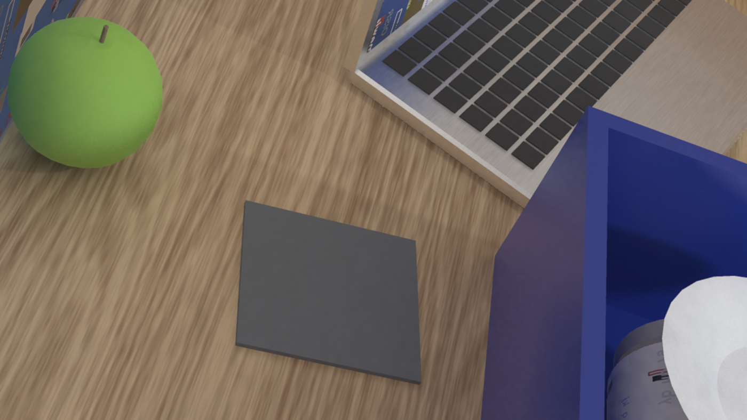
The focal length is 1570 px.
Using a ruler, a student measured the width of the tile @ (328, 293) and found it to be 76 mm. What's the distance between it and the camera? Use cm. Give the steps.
Physical size ~ 7.6 cm (given)
Edge pixels: (239, 272), (418, 310)
Size in pixels = sqrt((418 - 239)**2 + (310 - 272)**2) = 183 px
Distance from the camera = focal length * physical size / size in pixels = 1570 * 7.6 / 183 = 65.2 cm
